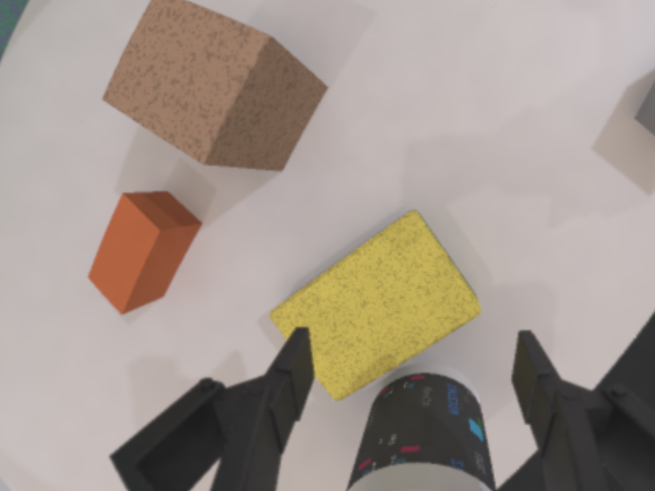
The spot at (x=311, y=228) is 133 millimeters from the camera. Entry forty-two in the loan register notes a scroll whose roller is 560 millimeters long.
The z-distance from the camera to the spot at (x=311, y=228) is 133 millimeters.
